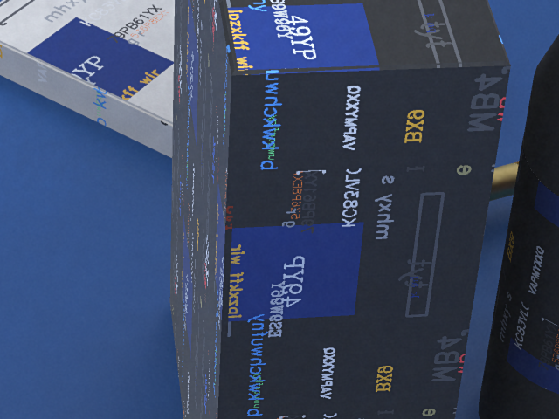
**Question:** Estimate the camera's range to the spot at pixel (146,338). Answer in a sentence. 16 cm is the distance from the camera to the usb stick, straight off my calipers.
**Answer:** That's 67 cm.

